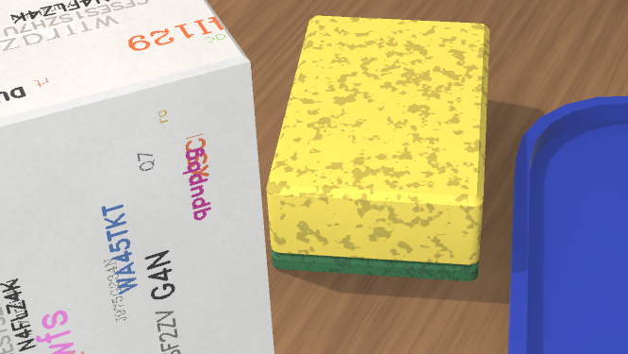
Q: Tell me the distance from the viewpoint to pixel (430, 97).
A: approx. 38.4 cm
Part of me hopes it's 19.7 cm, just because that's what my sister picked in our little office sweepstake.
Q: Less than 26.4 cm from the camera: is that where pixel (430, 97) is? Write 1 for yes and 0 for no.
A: 0
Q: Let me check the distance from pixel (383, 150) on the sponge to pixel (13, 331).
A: approx. 19.3 cm
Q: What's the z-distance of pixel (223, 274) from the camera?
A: approx. 19.6 cm
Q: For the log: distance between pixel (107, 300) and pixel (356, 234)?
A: approx. 17.5 cm
